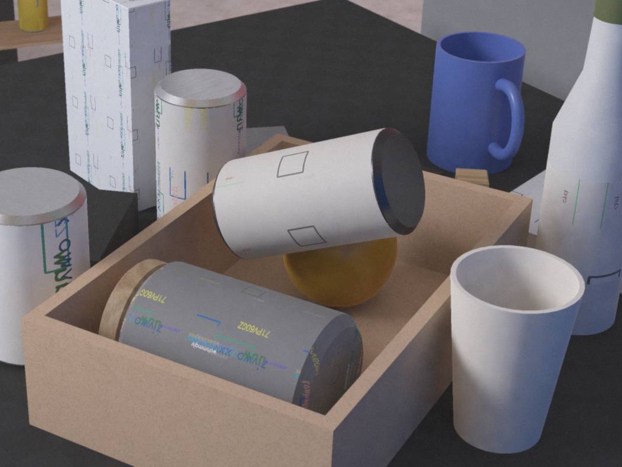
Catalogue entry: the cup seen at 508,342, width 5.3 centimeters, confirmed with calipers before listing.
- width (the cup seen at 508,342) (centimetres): 5.3
